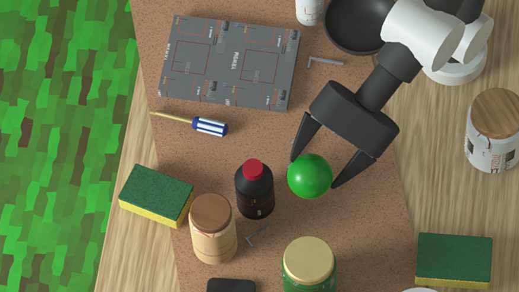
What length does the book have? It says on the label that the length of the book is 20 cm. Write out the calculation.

Physical size = 20.0 cm (given)
No estimate is needed, so the answer is 20.0 cm.
